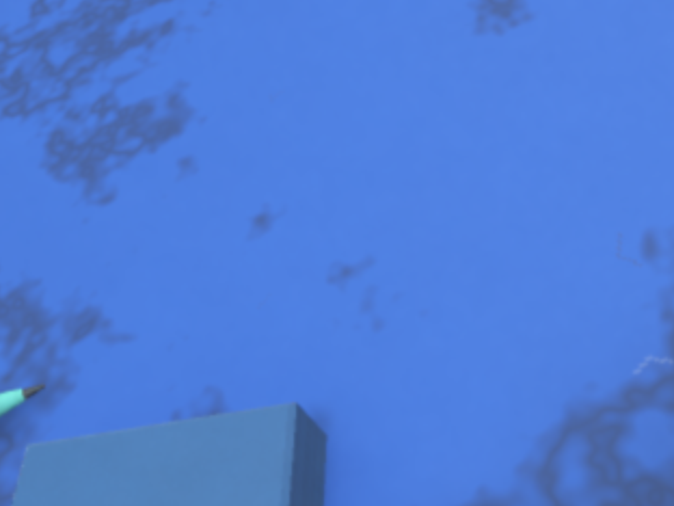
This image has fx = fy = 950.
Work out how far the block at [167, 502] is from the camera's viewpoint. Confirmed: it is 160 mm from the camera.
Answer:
160 mm.
